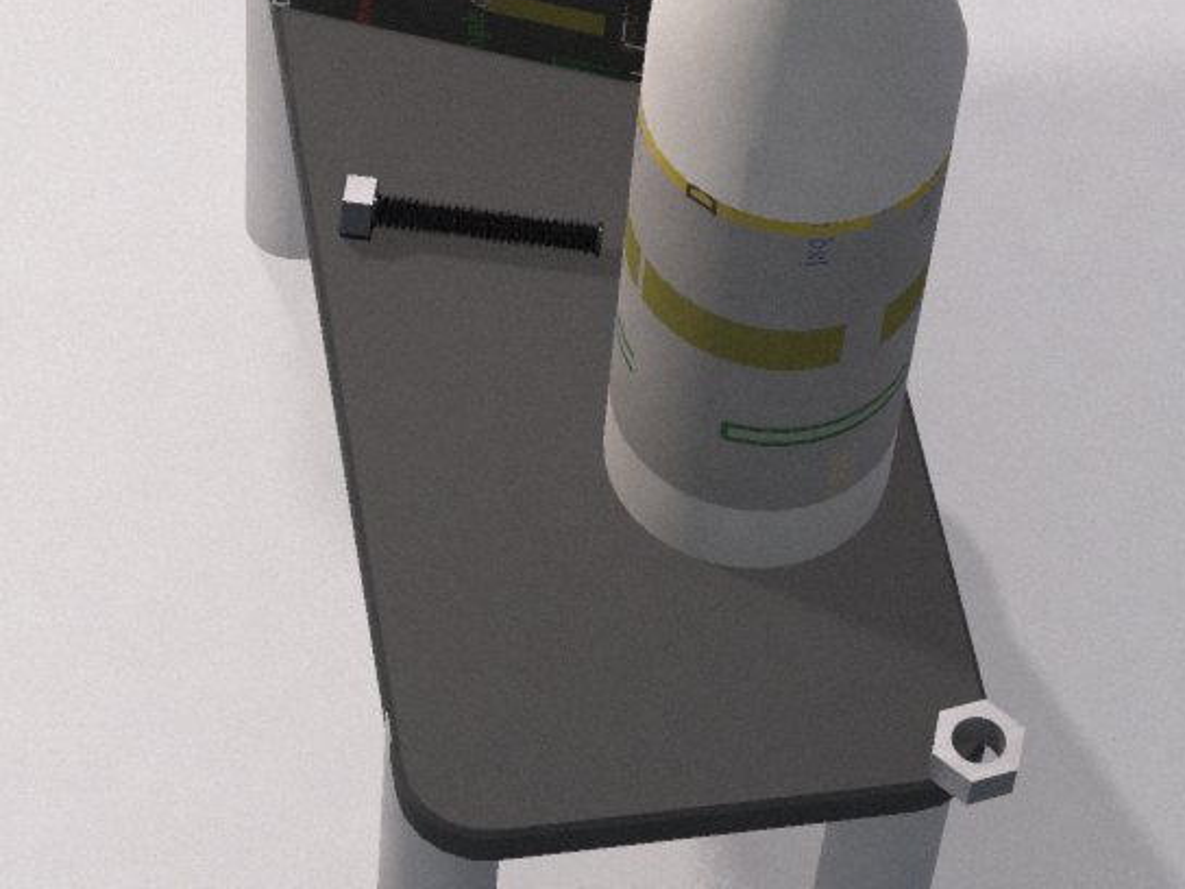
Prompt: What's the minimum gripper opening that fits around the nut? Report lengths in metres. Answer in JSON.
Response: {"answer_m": 0.013}

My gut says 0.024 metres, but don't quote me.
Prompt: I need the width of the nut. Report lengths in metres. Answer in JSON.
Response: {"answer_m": 0.013}

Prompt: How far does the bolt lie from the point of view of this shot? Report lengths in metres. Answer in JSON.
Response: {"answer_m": 0.726}

